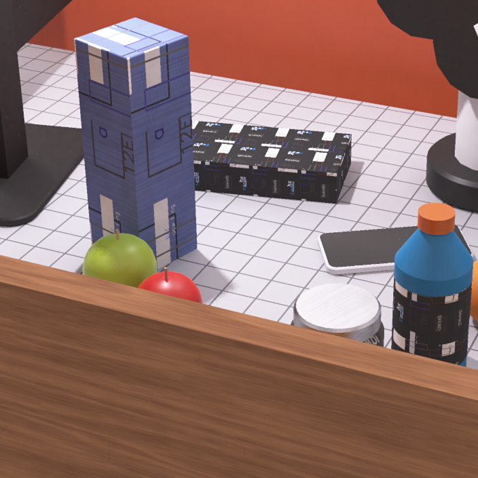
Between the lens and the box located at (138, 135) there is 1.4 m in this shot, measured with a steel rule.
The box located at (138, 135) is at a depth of 1.4 m.
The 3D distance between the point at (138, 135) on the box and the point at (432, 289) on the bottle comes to 0.372 m.
